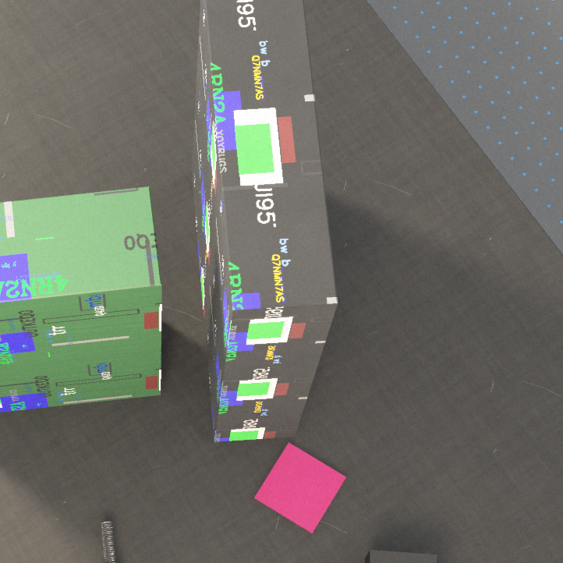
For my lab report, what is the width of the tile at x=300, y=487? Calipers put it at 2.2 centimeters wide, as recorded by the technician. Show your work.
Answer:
True size = 2.2 cm (given)
Answer: 2.2 cm
